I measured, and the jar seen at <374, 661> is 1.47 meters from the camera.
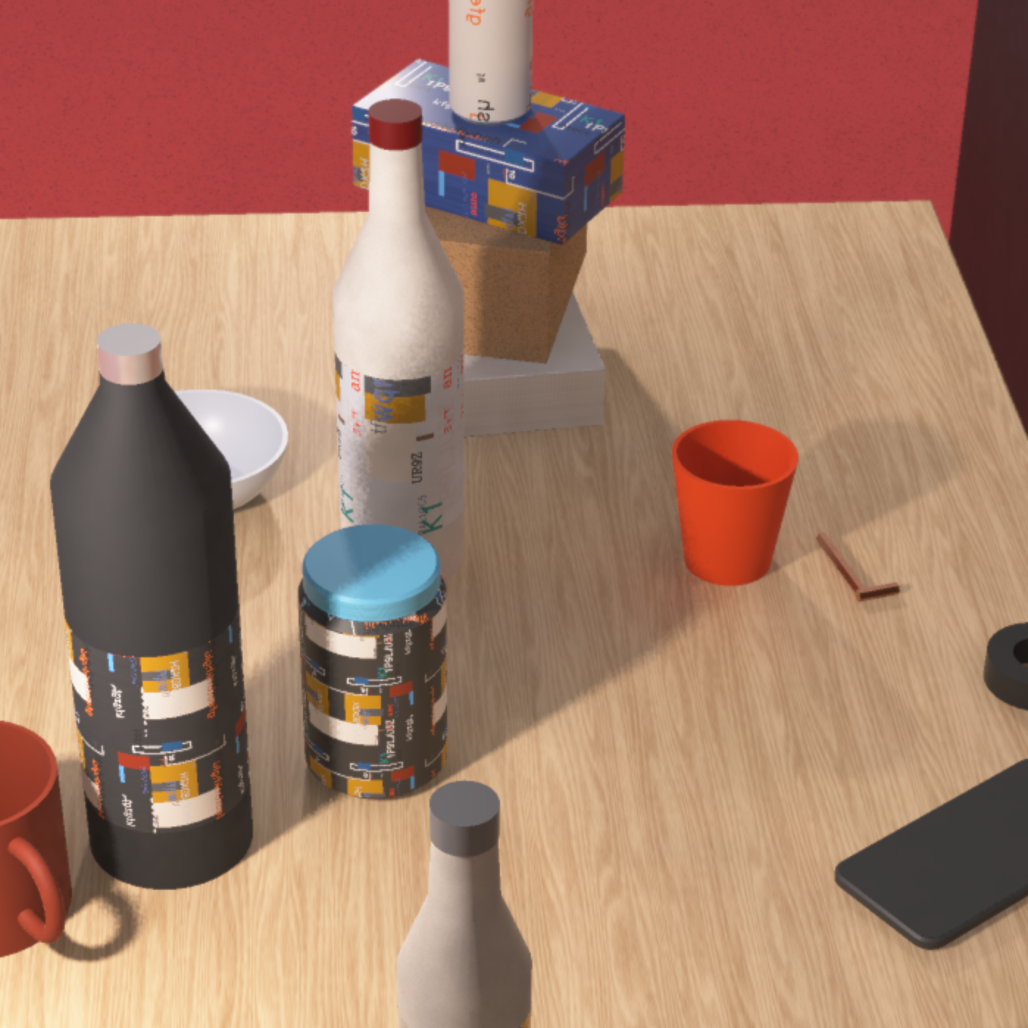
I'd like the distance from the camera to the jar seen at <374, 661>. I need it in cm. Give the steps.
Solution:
Depth ≈ 147.0 cm (as stated)
Answer: 147.0 cm
